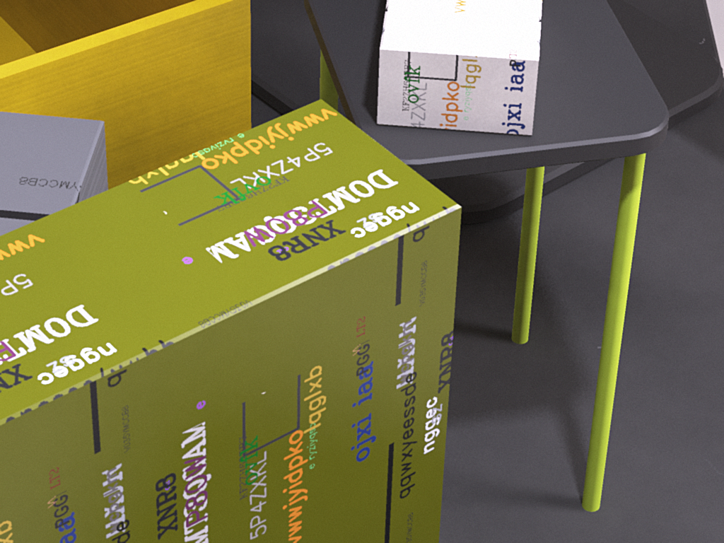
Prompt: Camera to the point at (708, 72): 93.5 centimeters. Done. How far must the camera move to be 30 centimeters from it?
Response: It works out to 63.5 centimeters.

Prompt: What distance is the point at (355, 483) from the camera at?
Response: It's 59.3 centimeters away.

